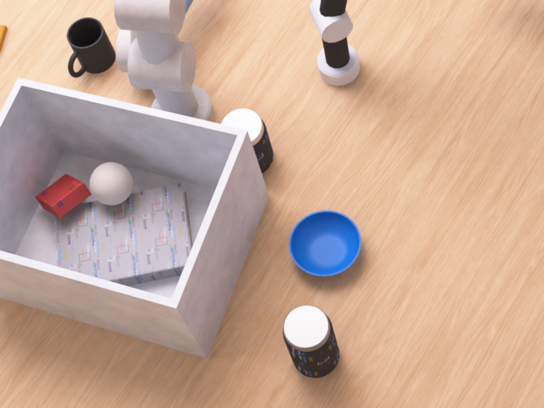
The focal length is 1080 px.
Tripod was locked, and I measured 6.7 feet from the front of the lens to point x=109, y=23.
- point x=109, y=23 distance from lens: 6.7 feet.
